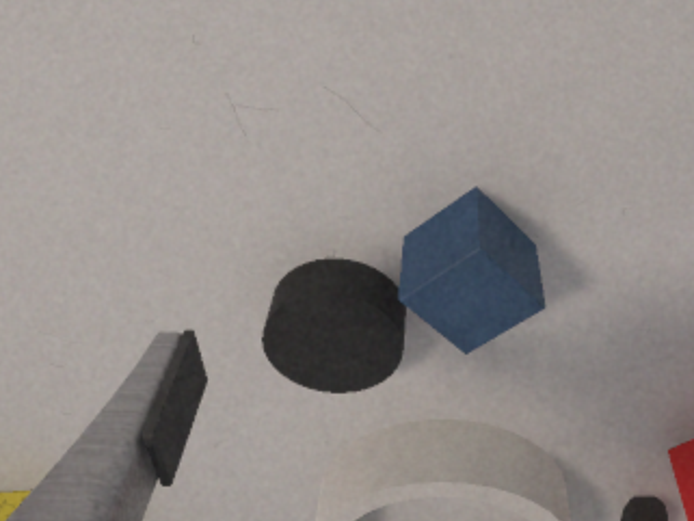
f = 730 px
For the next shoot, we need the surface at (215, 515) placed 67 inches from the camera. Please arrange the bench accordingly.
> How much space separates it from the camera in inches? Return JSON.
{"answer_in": 12}
